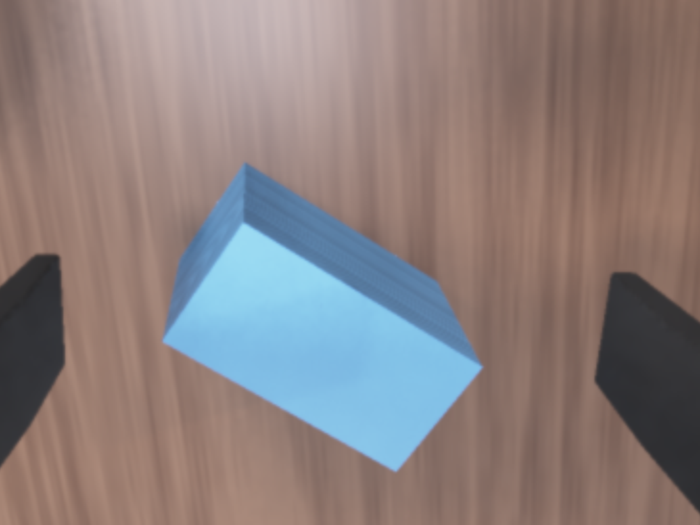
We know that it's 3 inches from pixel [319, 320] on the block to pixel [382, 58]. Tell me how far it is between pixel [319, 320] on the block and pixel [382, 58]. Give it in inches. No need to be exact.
3 inches
